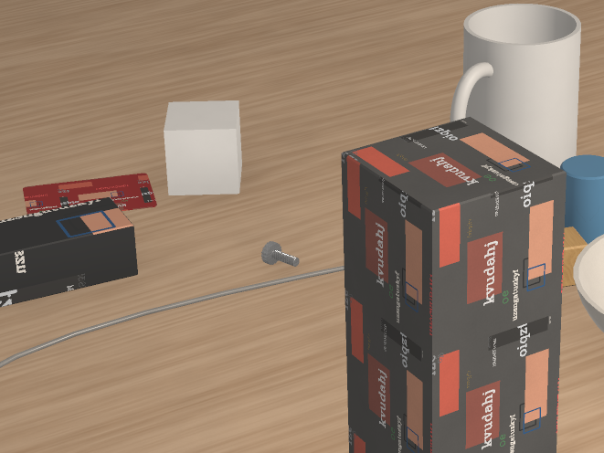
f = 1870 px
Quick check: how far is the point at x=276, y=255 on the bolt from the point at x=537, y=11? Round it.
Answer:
About 27 cm
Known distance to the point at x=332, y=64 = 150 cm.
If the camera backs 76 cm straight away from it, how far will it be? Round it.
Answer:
226 cm
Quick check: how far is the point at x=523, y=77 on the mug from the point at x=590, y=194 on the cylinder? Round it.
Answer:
About 11 cm
